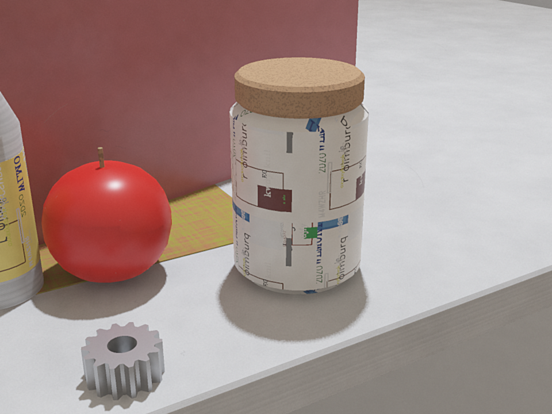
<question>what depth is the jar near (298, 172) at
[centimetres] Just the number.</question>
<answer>33.7</answer>
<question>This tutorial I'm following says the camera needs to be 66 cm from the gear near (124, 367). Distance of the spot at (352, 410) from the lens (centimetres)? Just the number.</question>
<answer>149.8</answer>
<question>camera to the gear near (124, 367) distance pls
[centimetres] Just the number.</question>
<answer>29.2</answer>
